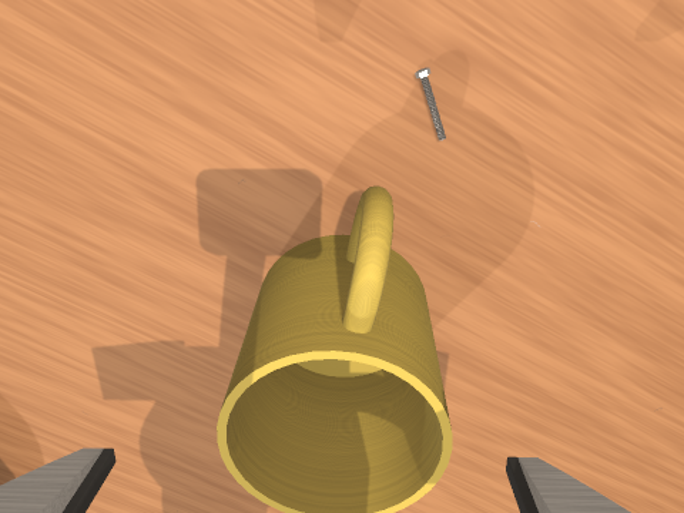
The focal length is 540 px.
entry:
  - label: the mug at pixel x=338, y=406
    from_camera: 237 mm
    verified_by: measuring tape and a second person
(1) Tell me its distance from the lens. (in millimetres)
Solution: 237
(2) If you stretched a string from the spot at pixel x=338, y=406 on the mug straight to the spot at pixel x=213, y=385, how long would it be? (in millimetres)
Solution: 68
